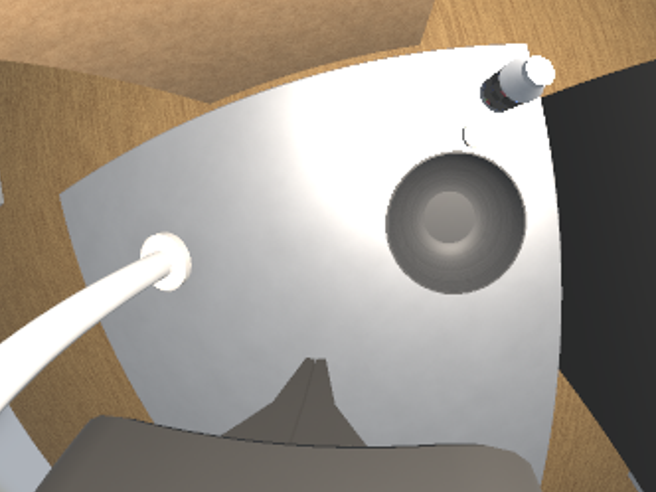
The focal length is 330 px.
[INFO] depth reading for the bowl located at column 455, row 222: 0.403 metres
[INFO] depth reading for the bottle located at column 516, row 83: 0.264 metres
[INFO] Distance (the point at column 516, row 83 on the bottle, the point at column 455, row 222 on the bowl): 0.193 metres
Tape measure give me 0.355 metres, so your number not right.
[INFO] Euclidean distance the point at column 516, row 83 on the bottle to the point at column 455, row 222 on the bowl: 0.355 metres
